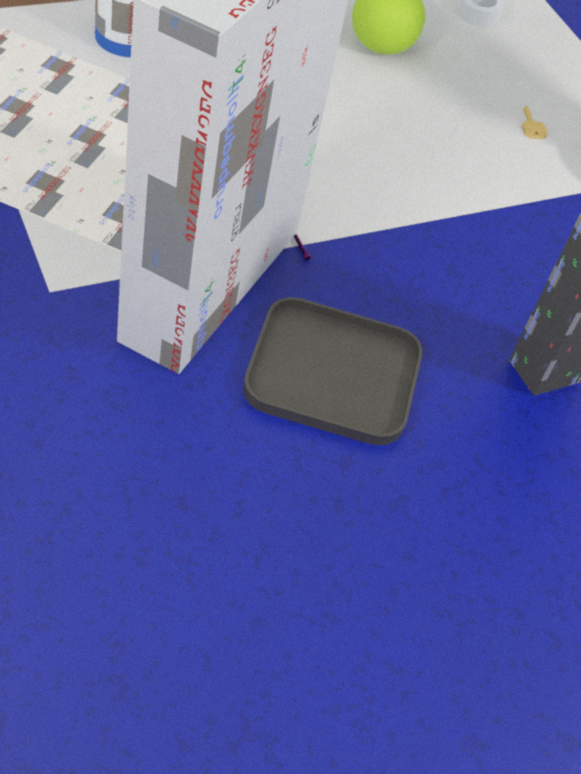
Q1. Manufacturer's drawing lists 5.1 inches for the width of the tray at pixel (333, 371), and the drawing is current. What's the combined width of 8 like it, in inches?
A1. 40.8

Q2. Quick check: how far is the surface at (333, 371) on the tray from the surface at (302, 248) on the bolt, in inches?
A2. 5.3

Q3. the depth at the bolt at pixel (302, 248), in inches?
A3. 37.5

